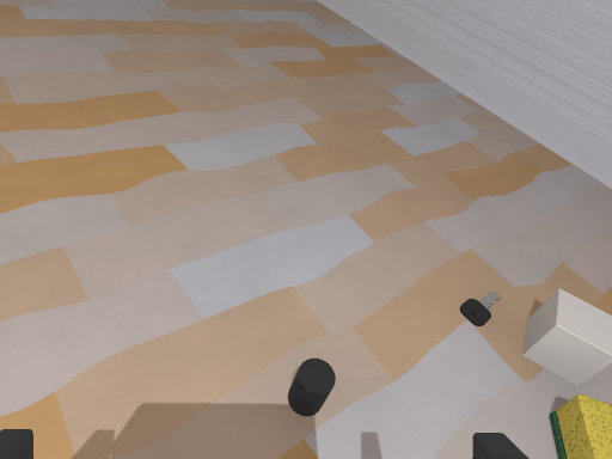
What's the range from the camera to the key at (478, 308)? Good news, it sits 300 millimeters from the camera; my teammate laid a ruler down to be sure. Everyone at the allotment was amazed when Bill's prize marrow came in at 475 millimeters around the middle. 300 millimeters.
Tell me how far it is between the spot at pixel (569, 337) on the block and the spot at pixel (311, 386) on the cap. 168 millimeters.
